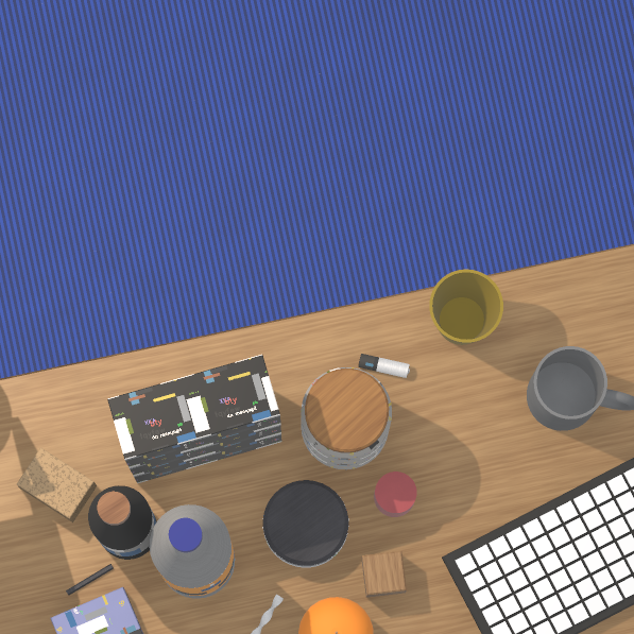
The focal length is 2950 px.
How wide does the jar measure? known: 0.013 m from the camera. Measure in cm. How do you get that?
0.013 m can't be right, so I'll go by the picture.
Distance from the camera ≈ 282.2 cm
Edge pixels: (302, 418), (391, 418)
Size in pixels = 391 - 302 = 89 px
Physical size = distance from the camera * size in pixels / focal length = 282.2 * 89 / 2950 = 8.5 cm
